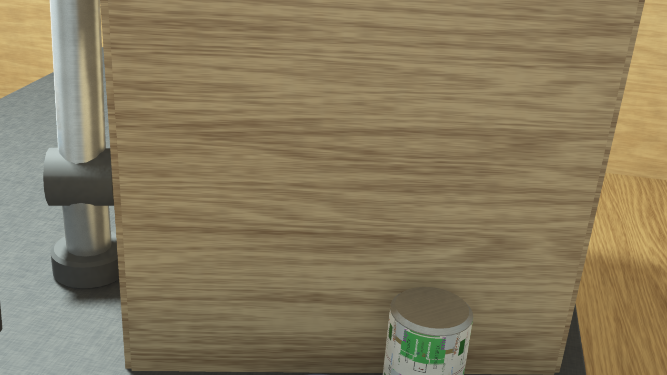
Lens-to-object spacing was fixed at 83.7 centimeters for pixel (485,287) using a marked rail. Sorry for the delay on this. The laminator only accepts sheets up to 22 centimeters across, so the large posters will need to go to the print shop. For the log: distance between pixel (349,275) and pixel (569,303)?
25.1 centimeters
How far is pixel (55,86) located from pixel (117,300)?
28.1 centimeters
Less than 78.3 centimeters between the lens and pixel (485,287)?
no
